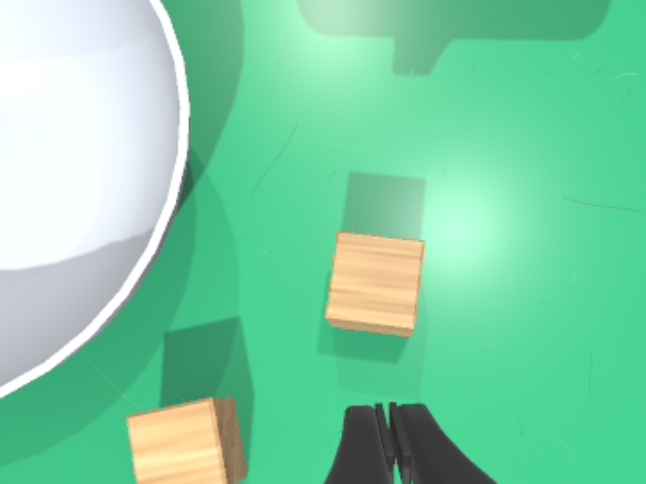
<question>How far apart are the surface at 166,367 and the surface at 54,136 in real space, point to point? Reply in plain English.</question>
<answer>The distance is about 109 millimetres.</answer>
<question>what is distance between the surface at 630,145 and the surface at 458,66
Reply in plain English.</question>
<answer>About 75 millimetres apart.</answer>
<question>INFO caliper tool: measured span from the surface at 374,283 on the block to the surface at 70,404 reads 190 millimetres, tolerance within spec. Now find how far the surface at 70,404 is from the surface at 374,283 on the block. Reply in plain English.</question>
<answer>It's 190 millimetres, as stated.</answer>
